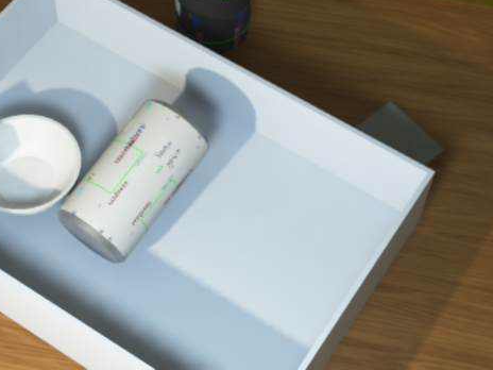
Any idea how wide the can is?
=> About 64 mm across.
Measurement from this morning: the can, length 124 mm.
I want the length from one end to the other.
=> It's 124 mm long.
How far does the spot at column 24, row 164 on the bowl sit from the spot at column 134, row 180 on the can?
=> 125 mm
